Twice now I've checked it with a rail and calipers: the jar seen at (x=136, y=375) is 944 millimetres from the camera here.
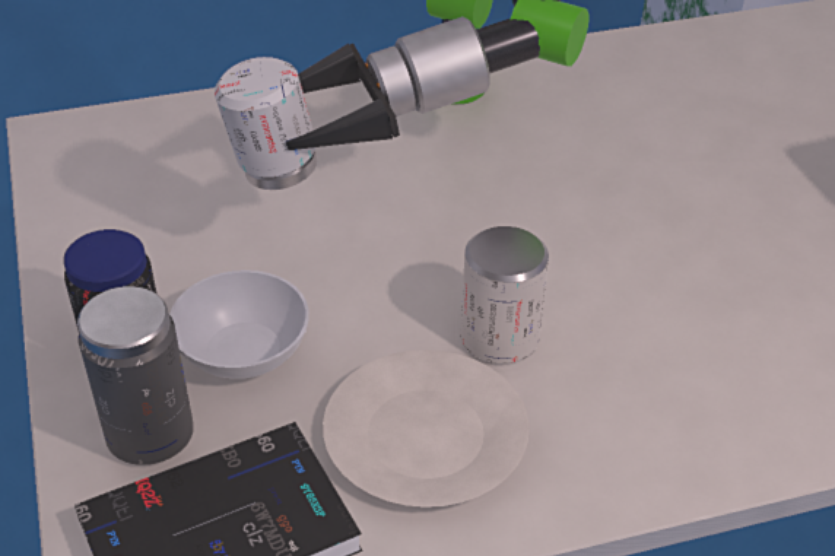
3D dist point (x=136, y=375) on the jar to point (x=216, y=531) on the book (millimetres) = 138
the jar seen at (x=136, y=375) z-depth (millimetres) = 944
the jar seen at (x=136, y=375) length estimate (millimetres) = 155
